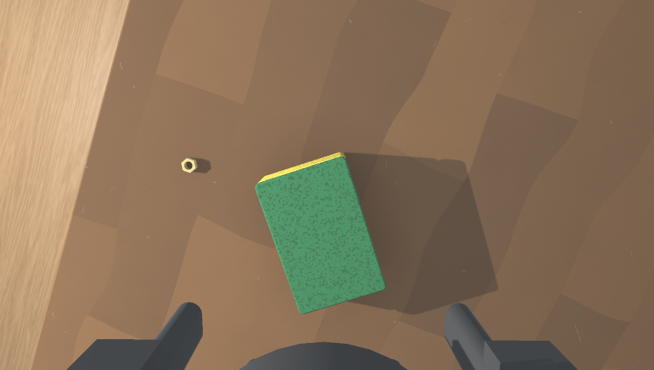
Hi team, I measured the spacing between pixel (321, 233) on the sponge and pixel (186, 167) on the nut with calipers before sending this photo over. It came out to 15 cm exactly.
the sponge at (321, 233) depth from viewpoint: 38 cm.
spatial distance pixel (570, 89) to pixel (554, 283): 20 cm.
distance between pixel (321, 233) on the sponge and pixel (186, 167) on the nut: 15 cm.
